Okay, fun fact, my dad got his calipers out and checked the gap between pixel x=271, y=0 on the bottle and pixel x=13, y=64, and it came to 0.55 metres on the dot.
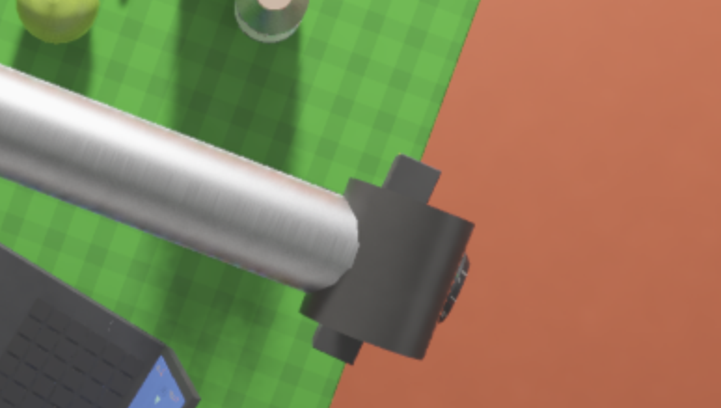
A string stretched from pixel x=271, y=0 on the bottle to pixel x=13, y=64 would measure 0.55 metres.
